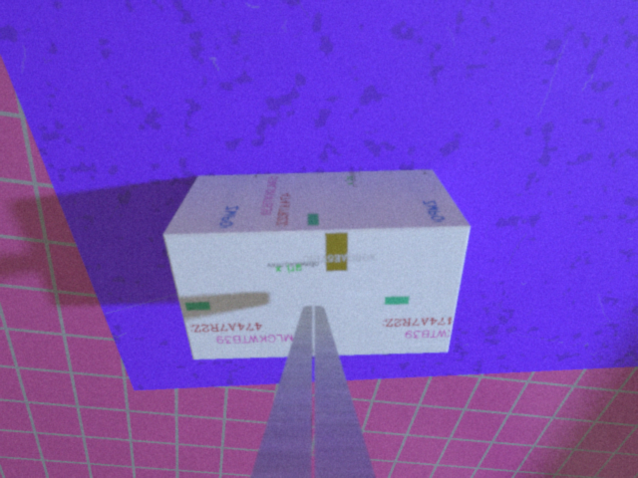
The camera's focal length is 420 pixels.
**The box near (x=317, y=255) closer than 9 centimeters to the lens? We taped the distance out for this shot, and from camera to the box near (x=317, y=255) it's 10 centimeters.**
no

